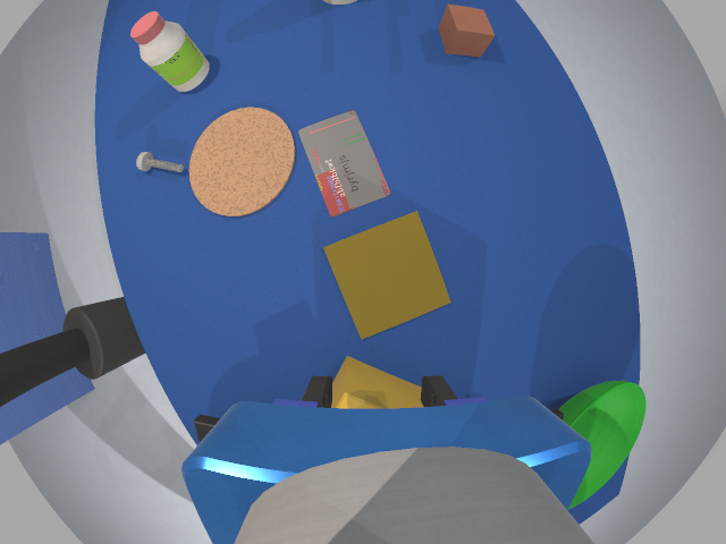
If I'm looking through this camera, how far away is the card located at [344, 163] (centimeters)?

roughly 23.1 centimeters

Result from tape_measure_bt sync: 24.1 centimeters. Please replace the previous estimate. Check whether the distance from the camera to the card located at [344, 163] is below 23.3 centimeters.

no

